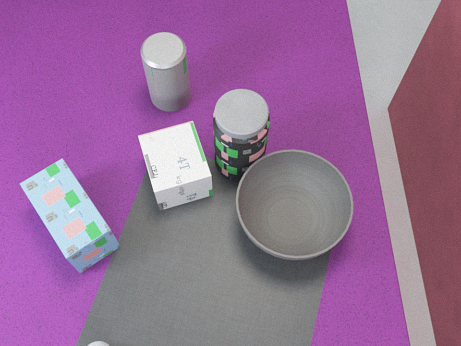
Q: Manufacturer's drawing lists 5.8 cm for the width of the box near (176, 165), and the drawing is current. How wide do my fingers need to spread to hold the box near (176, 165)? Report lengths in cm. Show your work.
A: Physical span = 5.8 cm (given)
There's nothing to calculate: the width is 5.8 cm.
